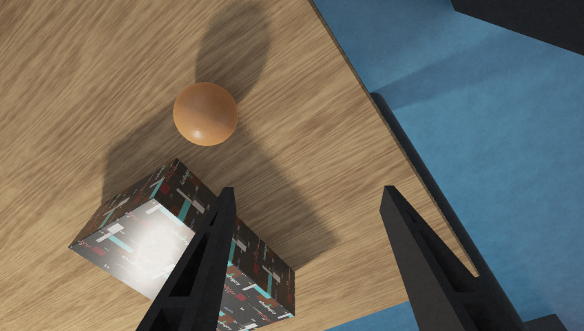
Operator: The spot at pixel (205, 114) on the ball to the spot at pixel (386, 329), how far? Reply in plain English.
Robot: approx 211 centimeters
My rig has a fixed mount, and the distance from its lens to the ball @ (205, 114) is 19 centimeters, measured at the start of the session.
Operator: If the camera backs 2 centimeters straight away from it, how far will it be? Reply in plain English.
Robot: That comes to 21 centimeters.
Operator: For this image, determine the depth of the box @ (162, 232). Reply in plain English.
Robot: Depth: 23.6 centimeters.
